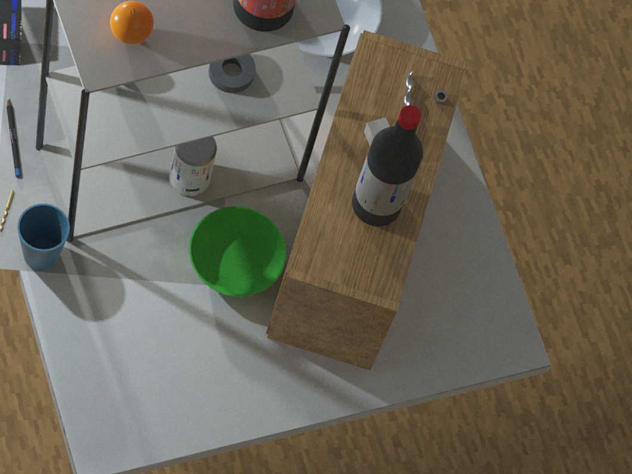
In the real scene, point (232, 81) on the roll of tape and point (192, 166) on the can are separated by 0.18 meters, point to point.
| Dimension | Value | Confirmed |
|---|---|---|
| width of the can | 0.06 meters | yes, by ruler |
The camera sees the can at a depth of 3.59 meters.
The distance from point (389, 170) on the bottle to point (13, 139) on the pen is 0.68 meters.
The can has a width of 0.06 meters.
